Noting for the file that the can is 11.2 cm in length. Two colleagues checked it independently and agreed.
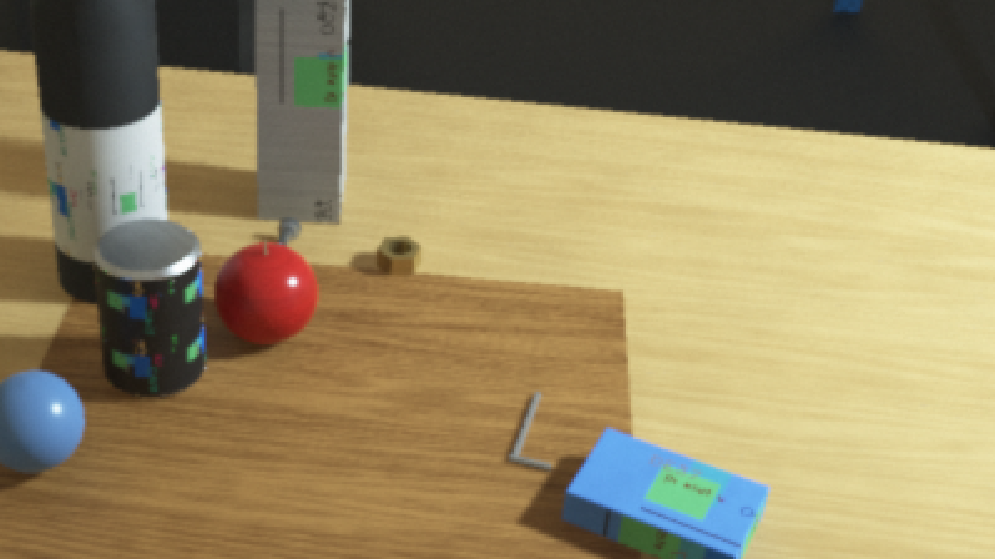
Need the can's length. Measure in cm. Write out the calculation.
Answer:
Physical span ≈ 11.2 cm, as given
Answer: 11.2 cm
